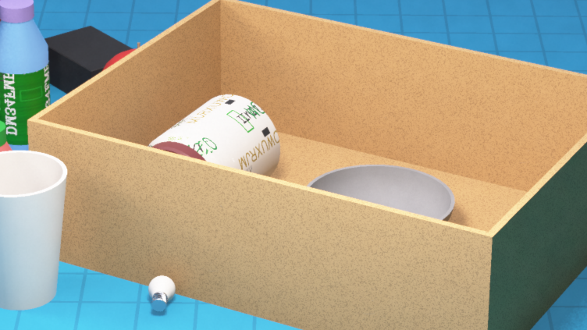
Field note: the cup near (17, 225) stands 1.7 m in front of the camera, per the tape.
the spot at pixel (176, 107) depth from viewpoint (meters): 1.97
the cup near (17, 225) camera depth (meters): 1.7
